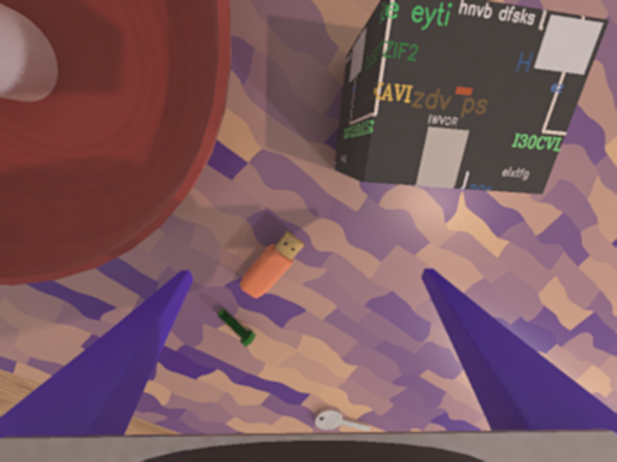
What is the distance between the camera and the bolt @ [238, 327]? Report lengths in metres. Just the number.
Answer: 0.15
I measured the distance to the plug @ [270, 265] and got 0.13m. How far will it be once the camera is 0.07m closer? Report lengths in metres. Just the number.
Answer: 0.06
